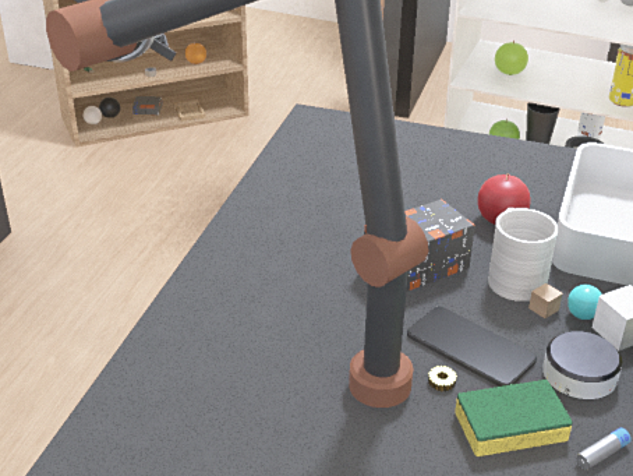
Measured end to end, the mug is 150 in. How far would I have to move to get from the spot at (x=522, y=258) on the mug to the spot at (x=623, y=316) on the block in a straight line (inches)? About 5.5 in.
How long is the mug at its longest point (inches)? Roughly 4.6 in. The 150 in figure must have the wrong number or unit.
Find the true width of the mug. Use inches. About 2.8 in.
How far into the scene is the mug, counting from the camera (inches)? About 46.6 in.
